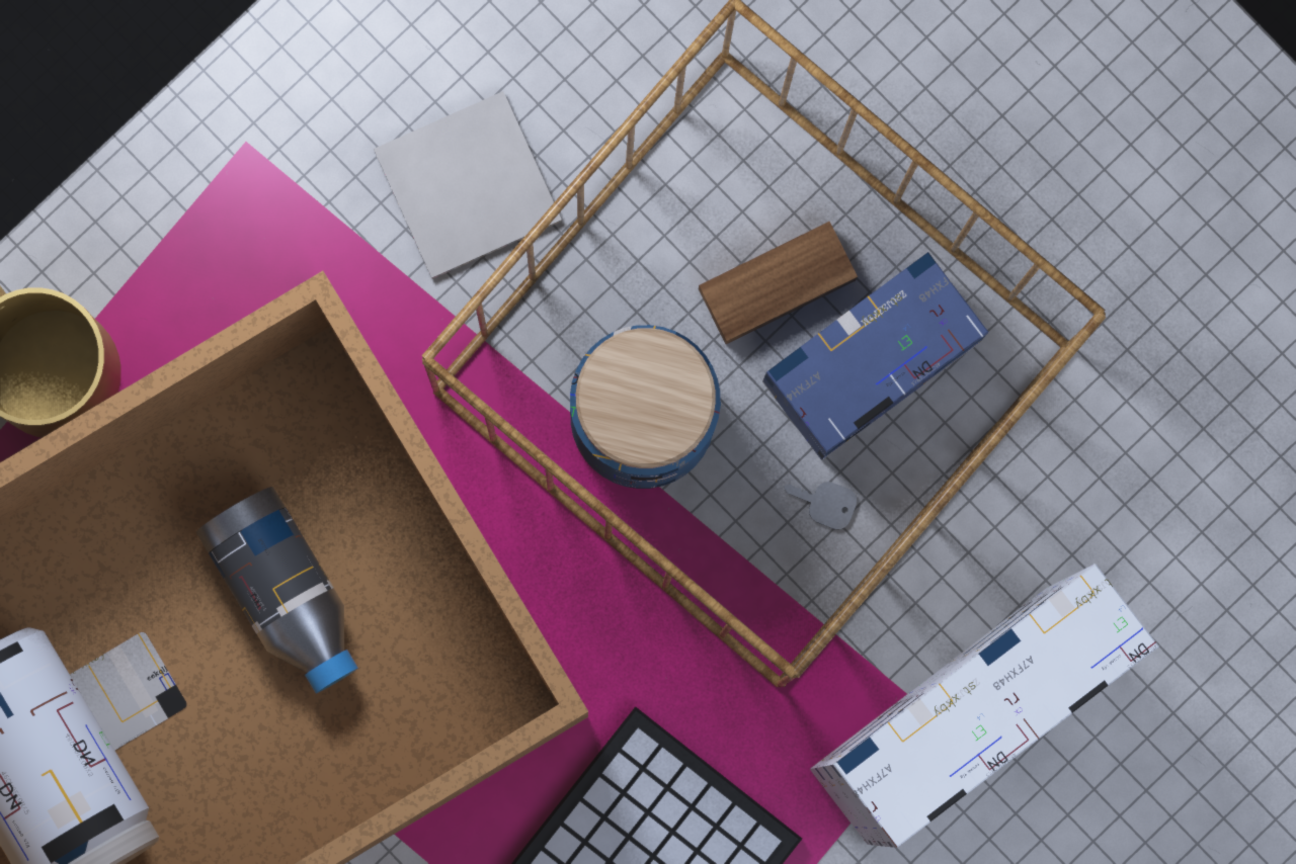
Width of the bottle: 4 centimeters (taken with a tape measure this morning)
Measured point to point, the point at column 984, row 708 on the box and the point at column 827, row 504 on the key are 25 centimeters apart.
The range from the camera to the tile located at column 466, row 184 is 236 centimeters.
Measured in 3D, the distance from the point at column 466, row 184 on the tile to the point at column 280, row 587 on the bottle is 21 centimeters.
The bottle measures 4 centimeters across.
